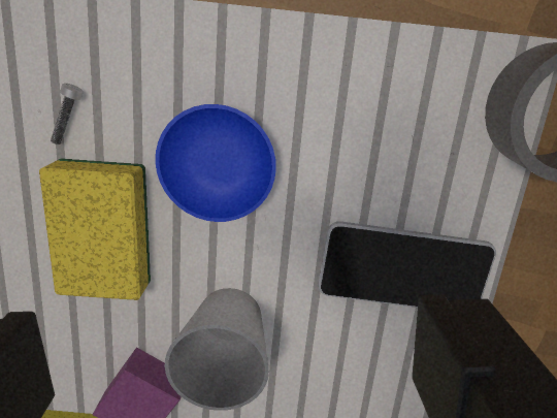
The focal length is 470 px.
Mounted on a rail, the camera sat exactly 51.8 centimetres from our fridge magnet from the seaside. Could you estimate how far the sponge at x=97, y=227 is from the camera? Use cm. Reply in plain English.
Approximately 37.6 centimeters.
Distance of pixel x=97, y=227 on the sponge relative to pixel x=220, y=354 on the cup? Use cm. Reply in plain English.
About 15.6 centimeters, straight-line.
